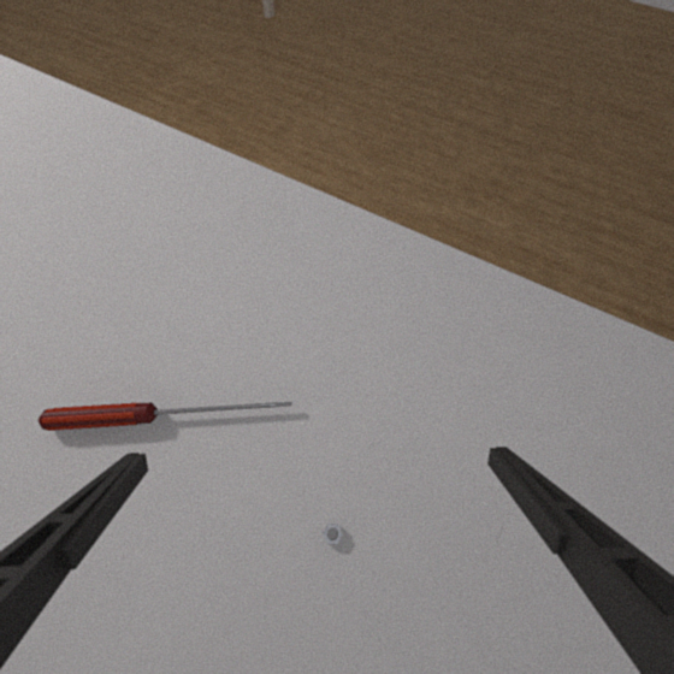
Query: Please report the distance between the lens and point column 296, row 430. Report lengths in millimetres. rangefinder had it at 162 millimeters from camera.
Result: 162 millimeters.
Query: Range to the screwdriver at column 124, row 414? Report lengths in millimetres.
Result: 151 millimeters.
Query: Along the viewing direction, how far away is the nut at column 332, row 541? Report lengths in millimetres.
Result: 139 millimeters.
